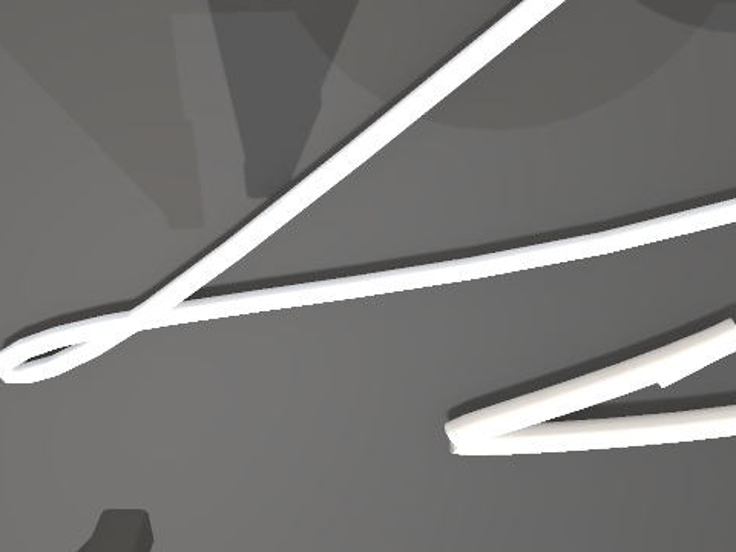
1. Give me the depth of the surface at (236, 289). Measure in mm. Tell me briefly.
About 160 millimeters.
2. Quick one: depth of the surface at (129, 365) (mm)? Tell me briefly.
Approximately 170 millimeters.
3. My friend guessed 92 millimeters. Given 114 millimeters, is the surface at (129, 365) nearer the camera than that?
nope
